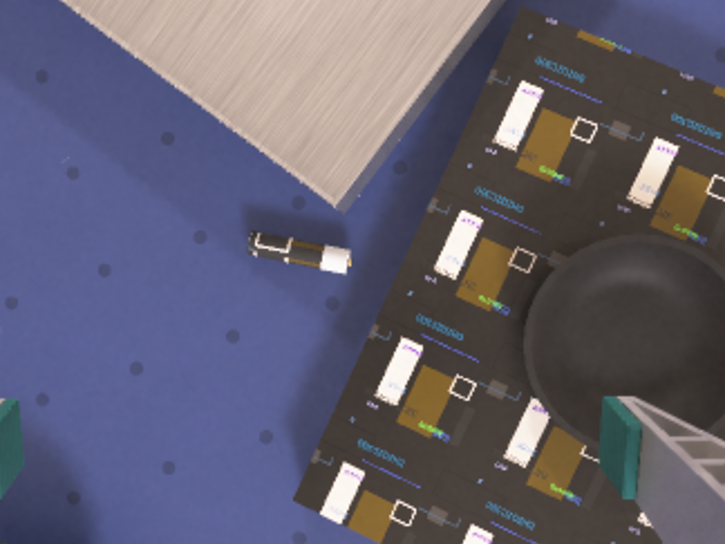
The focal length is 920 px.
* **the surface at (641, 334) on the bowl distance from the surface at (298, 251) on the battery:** 142 millimetres
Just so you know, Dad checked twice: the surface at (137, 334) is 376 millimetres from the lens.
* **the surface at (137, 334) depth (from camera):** 376 millimetres
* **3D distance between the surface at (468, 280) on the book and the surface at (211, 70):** 135 millimetres
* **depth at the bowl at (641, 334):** 345 millimetres
